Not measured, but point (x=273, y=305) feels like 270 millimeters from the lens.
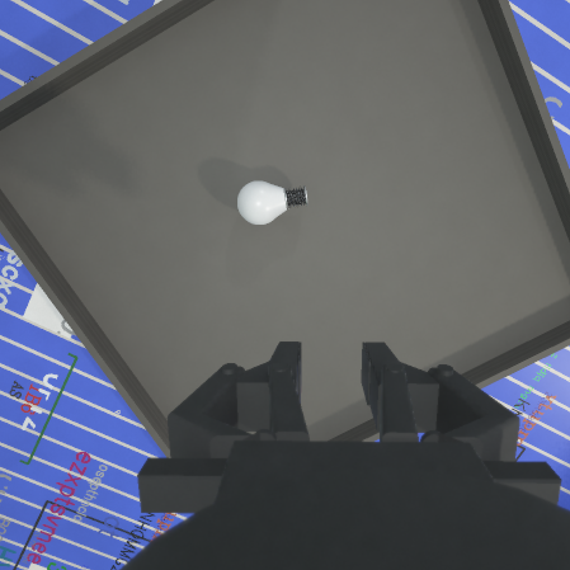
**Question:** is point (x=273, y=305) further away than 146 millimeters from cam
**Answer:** Yes

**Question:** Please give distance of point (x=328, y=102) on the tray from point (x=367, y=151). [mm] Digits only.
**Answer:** 35

